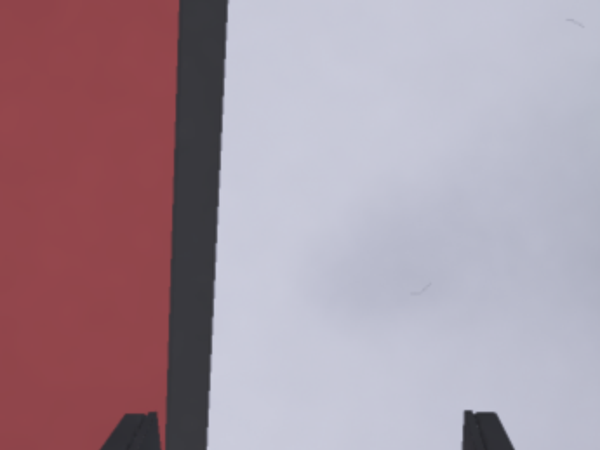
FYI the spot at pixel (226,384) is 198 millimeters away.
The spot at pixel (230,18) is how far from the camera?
~210 millimeters
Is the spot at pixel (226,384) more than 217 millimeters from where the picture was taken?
no
